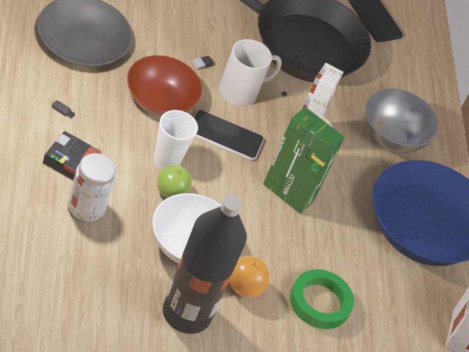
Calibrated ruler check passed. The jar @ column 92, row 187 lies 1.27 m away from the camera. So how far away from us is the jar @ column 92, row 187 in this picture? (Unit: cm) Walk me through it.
Distance = 127.0 cm (from the question)
No estimate is needed, so the answer is 127.0 cm.
